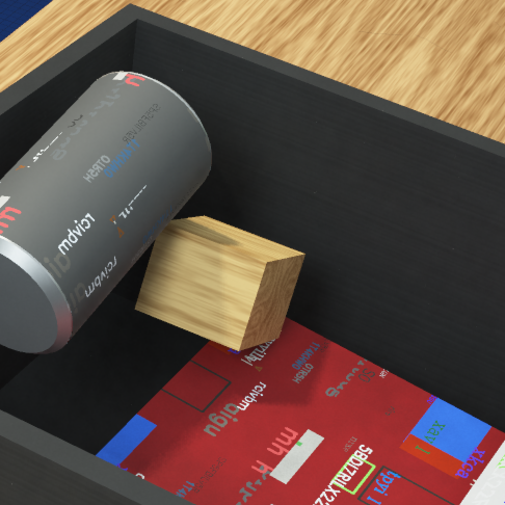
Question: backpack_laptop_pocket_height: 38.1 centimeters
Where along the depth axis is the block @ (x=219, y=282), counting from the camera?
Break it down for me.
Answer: Actual span ≈ 7.0 cm
Endpoints: (151, 256), (287, 308)
Span in pixels = sqrt((287 - 151)^2 + (308 - 256)^2) = 146 px
Focal length ≈ 1790 px
Depth = focal length * actual span / span in pixels = 1790 * 7.0 / 146 = 85.8 cm
